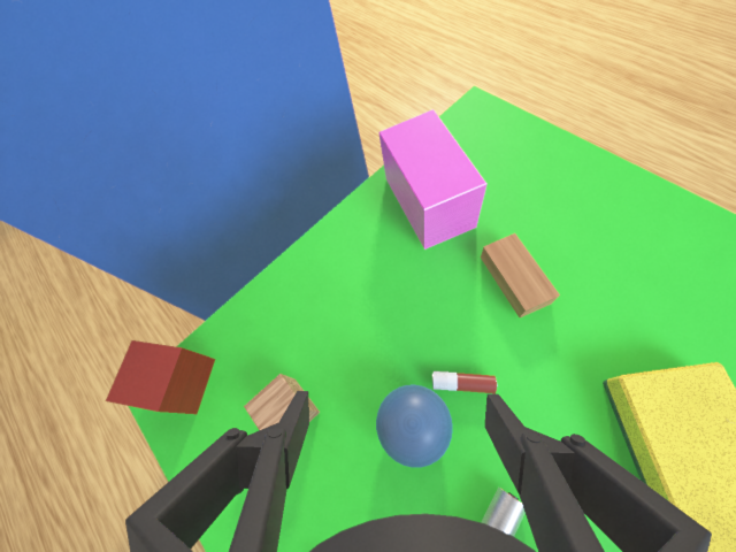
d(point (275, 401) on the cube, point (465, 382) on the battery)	0.15 m
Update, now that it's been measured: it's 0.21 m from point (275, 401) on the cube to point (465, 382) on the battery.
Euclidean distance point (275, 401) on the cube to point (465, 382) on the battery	0.21 m
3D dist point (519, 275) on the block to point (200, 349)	0.43 m
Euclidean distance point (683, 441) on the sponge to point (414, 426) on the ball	0.25 m
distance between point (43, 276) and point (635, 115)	2.85 m
